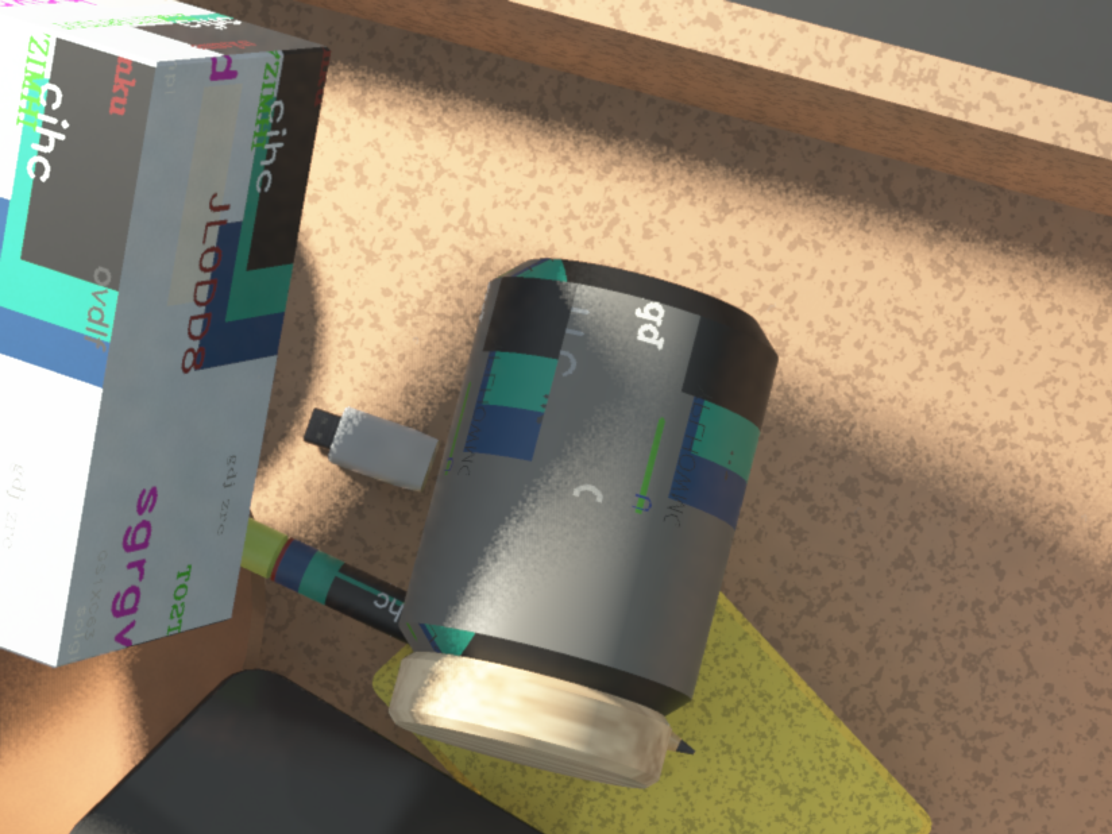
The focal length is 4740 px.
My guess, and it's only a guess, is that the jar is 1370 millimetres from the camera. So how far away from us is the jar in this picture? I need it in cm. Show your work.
Actual span: about 10.4 cm
Edges: (518, 762), (646, 275)
Span in pixels = sqrt((646 - 518)^2 + (762 - 275)^2) = 504 px
Depth = focal length * actual span / span in pixels = 4740 * 10.4 / 504 = 97.8 cm
